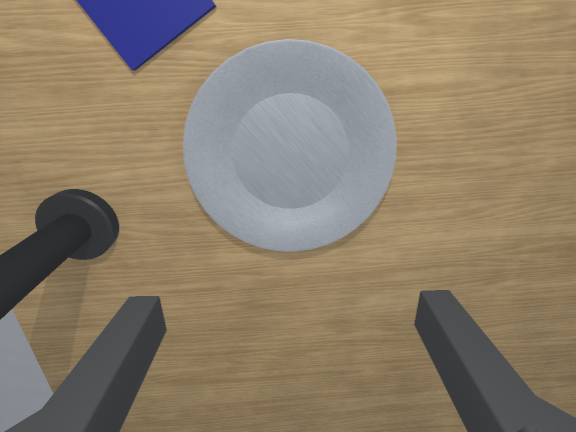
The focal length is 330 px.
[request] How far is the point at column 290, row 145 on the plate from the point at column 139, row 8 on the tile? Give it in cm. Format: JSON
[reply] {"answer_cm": 20.1}
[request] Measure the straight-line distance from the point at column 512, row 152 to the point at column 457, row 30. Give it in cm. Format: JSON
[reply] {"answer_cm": 16.5}
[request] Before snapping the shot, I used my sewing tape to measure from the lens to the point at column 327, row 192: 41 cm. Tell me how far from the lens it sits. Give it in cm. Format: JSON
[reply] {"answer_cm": 41}
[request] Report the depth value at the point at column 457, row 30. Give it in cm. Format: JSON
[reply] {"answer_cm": 34.5}
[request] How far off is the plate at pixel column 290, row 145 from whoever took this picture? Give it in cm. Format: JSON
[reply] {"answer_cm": 38.5}
